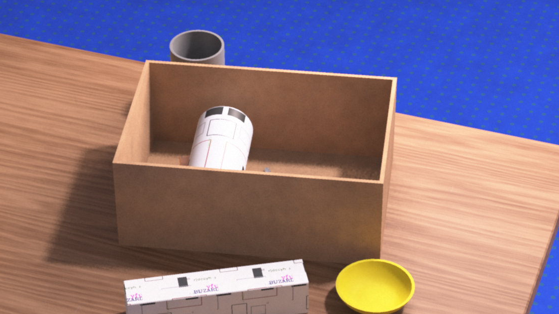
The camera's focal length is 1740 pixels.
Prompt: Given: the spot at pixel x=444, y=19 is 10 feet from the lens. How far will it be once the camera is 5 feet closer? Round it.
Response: 5 feet

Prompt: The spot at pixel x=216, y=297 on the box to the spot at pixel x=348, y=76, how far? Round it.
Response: roughly 1 foot

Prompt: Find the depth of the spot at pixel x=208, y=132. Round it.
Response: roughly 6 feet

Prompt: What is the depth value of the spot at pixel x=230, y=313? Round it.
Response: roughly 5 feet

